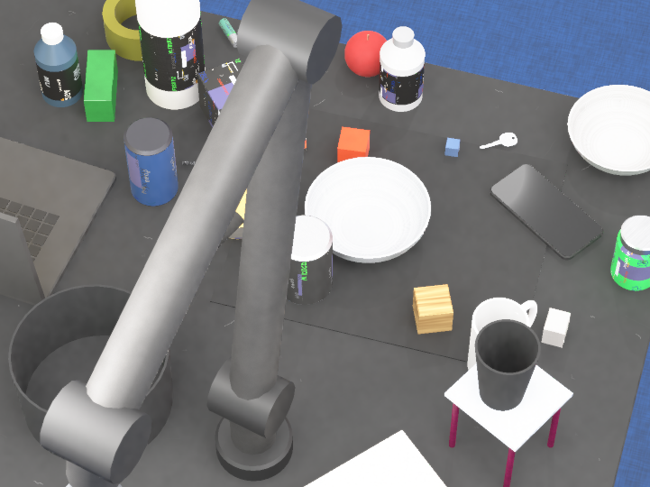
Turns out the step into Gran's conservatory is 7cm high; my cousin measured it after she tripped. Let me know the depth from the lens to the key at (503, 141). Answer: I'd estimate 268cm.
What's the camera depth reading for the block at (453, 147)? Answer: Close to 266cm.
